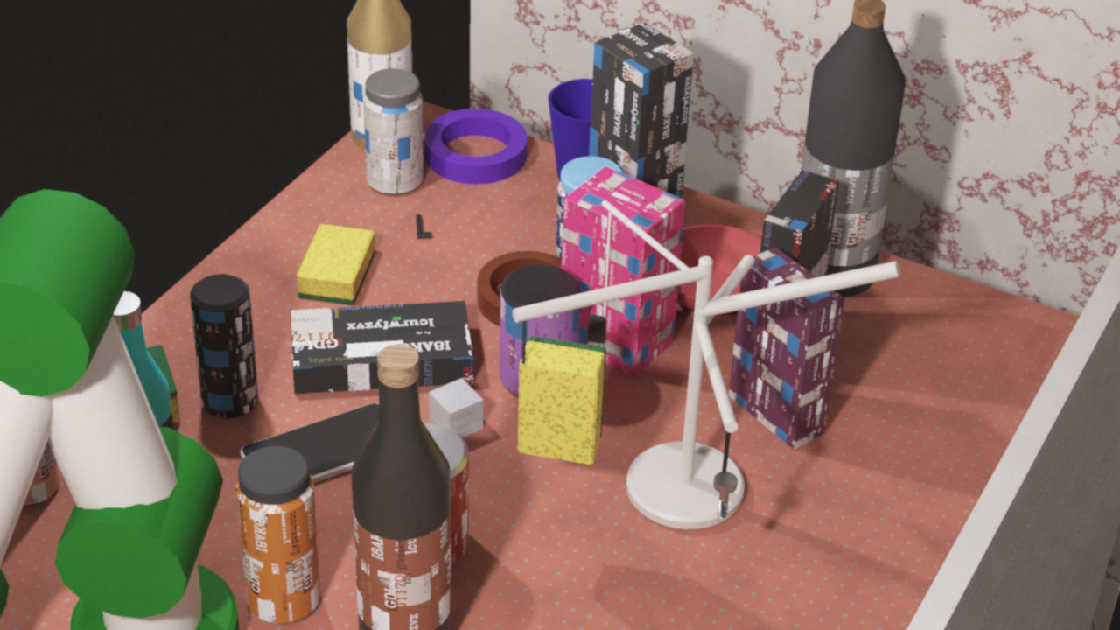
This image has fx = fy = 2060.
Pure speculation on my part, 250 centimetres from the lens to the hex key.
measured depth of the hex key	213 centimetres.
